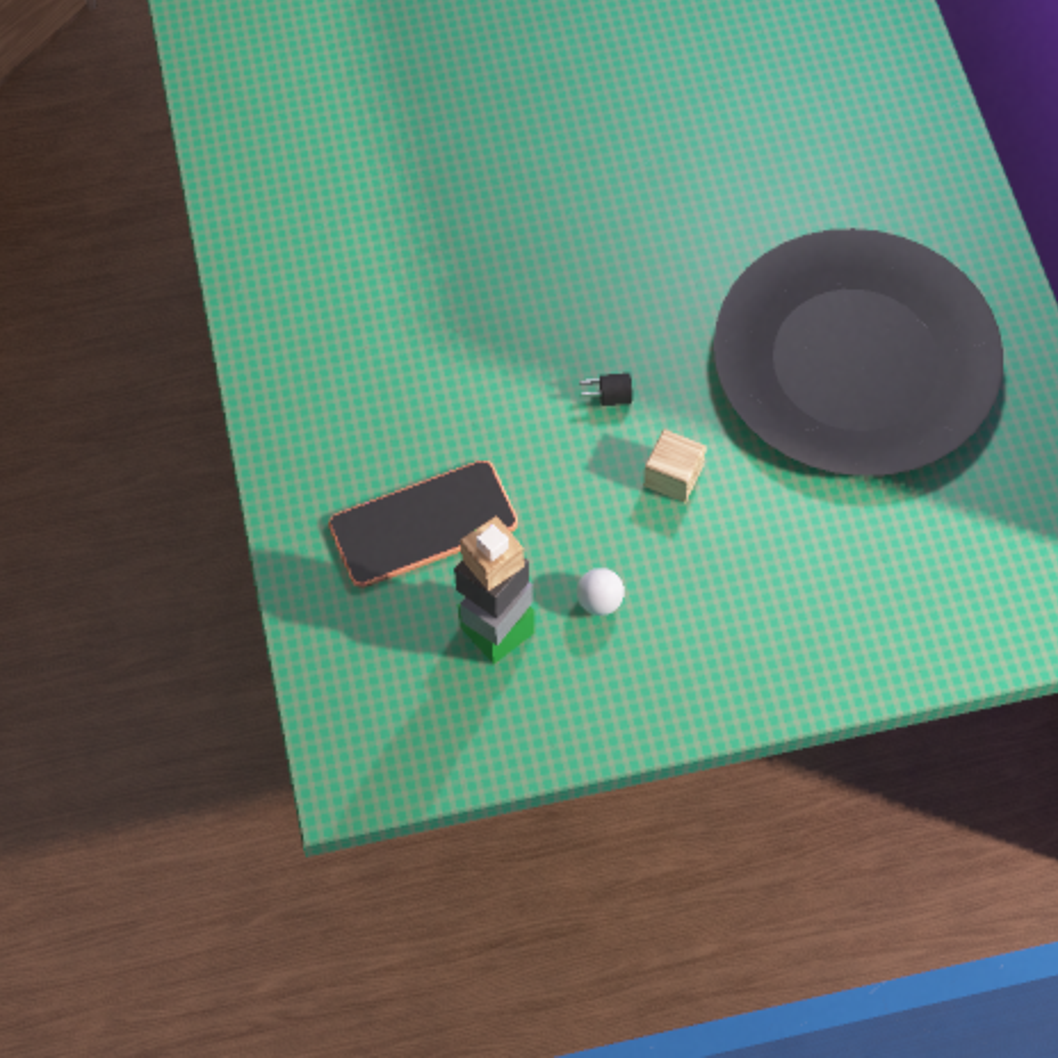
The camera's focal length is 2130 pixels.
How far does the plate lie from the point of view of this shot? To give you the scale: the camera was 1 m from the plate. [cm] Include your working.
Depth ≈ 100.0 cm (as stated)
So the depth is 100.0 cm.
